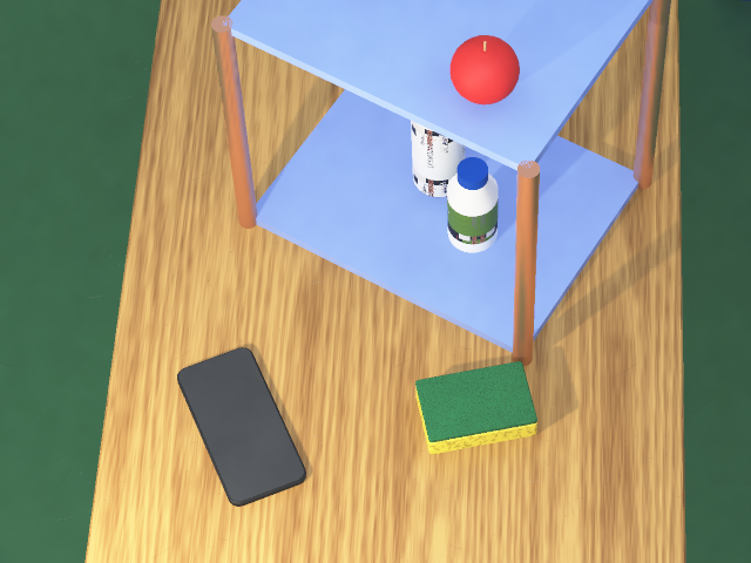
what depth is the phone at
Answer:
2.32 m
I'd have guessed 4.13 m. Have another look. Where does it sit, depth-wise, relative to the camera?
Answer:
2.32 m
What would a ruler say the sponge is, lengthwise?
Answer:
0.11 m
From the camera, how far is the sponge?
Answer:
2.3 m
